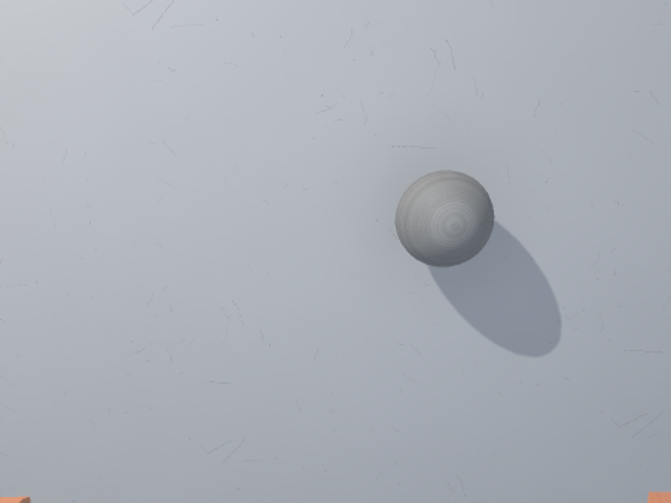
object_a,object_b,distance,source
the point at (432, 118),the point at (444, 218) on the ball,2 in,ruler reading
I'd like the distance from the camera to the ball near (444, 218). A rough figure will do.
7 in
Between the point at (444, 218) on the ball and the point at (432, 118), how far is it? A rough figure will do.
2 in
